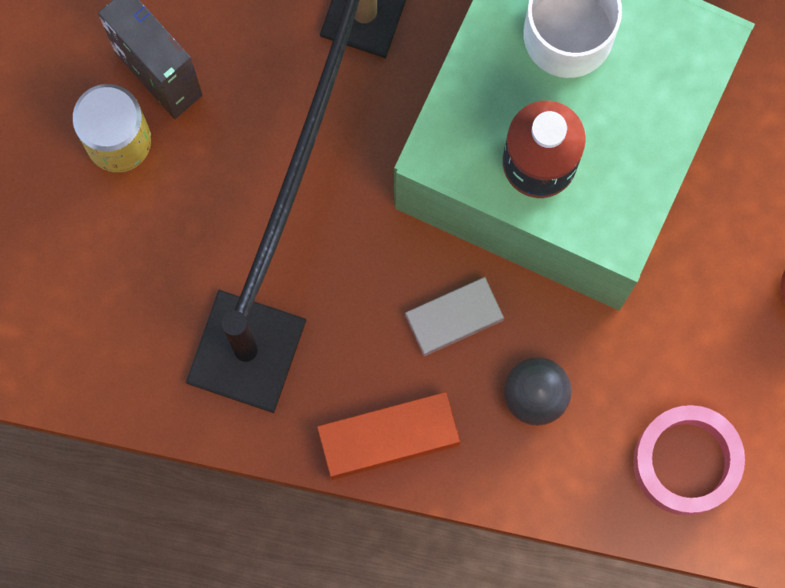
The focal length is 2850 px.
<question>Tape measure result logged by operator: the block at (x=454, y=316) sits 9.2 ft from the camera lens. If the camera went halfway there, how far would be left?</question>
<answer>4.6 ft.</answer>
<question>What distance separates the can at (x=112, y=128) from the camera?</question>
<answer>About 9 ft.</answer>
